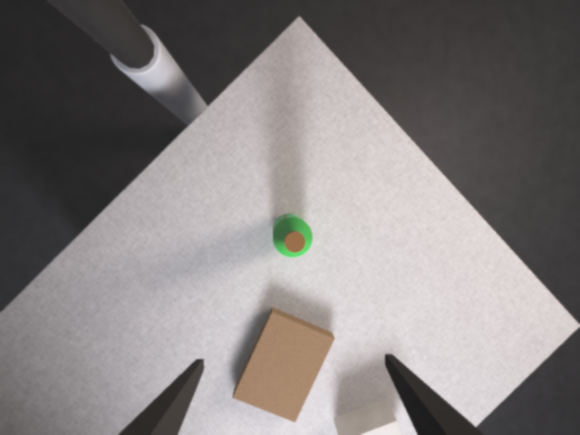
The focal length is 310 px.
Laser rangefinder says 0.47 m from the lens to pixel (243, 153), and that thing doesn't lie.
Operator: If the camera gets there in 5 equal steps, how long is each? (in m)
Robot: 0.094
